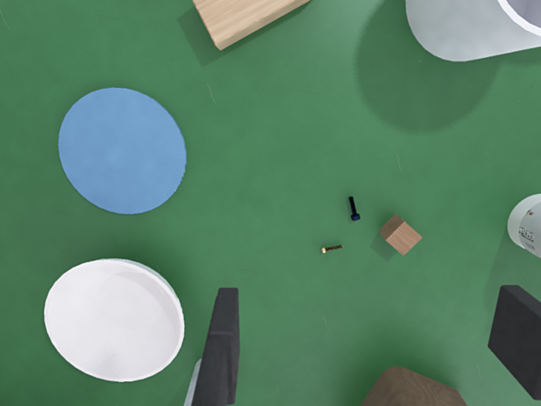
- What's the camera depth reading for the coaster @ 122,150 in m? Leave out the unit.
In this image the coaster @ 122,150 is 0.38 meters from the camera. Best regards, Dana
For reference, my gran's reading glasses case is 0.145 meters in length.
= 0.38
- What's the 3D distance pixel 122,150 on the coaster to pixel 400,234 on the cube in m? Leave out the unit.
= 0.306
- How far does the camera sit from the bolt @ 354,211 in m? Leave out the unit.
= 0.396
